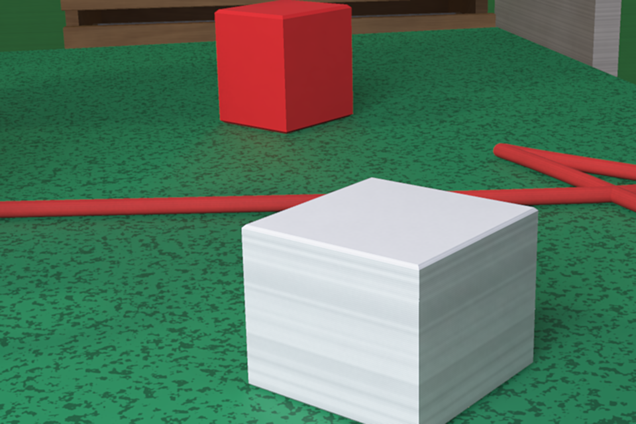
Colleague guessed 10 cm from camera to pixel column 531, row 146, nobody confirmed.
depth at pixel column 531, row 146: 42 cm.
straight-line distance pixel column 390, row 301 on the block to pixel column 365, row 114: 28 cm.
